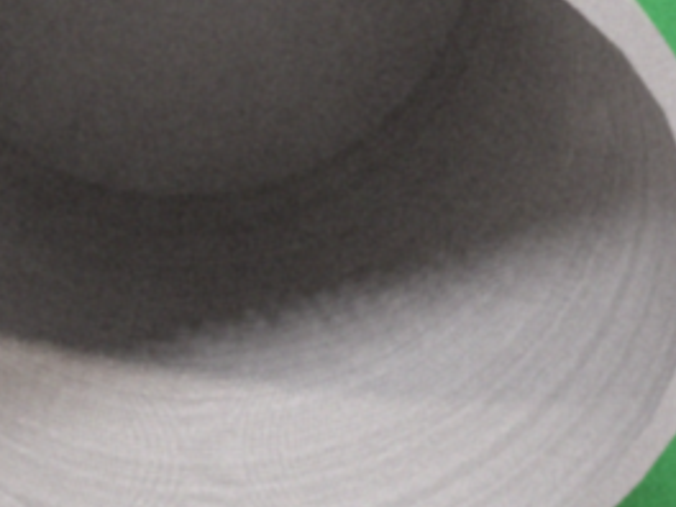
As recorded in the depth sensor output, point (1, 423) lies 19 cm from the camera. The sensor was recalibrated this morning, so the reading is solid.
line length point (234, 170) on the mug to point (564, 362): 9 cm
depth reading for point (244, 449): 21 cm
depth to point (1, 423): 19 cm
